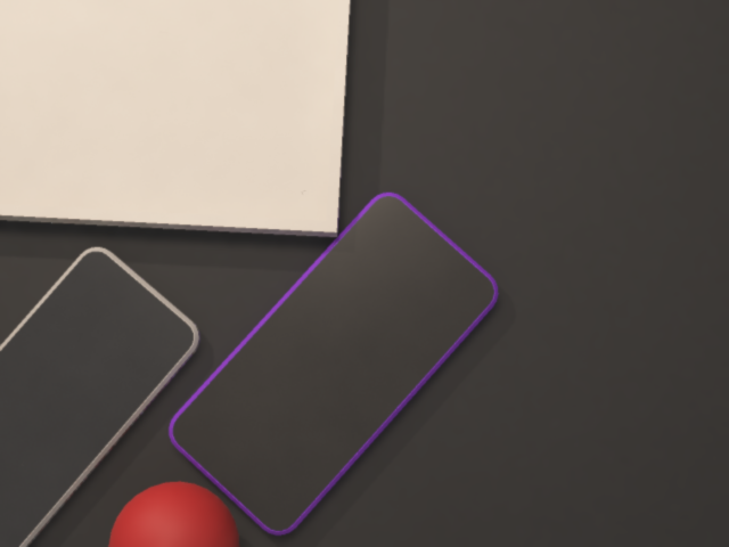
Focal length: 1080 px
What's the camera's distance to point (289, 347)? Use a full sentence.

The camera sees point (289, 347) at a depth of 50.6 cm.

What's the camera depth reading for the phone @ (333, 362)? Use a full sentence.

Relative to the camera, the phone @ (333, 362) sits at a depth of 50.5 cm.

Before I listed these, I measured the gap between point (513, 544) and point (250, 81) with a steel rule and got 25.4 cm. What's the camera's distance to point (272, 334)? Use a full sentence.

Along the camera's viewing axis, point (272, 334) is 50.7 cm out.

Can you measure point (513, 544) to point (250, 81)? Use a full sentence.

The Euclidean distance from point (513, 544) to point (250, 81) measures 25.4 cm.

